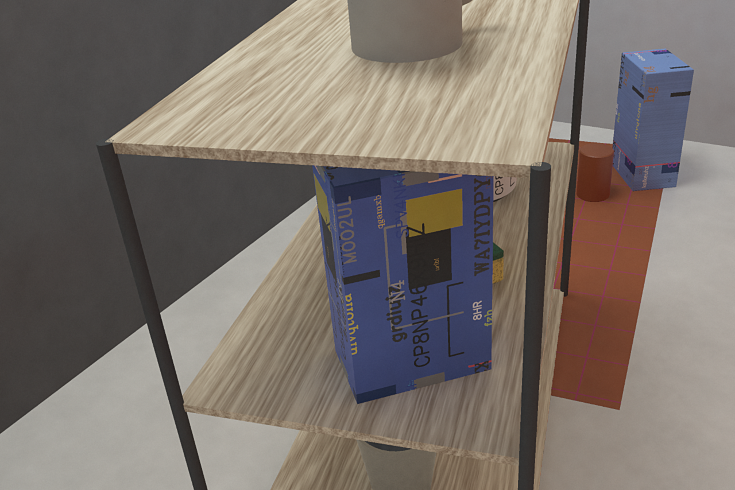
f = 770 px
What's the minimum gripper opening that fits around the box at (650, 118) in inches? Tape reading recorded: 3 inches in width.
3 inches

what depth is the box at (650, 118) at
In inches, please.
around 30.4 inches

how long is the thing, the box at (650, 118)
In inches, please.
around 5.7 inches

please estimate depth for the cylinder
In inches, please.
around 30.9 inches

